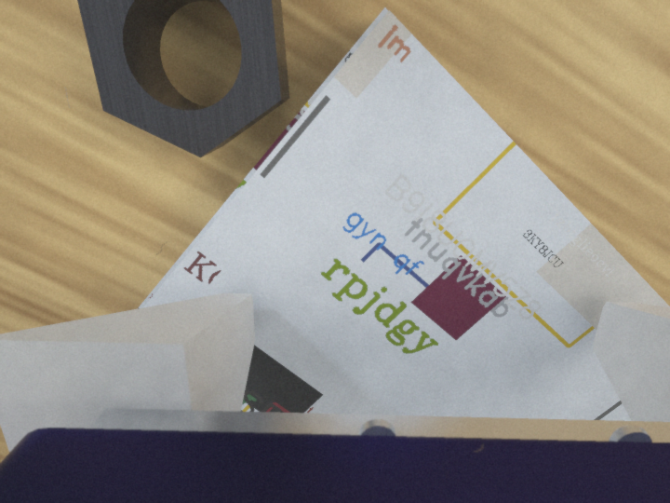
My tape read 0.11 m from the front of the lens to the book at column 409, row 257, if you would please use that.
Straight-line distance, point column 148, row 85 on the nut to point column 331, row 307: 0.07 m.
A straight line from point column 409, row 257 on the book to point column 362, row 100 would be 0.04 m long.
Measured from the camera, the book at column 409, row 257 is 0.11 m away.
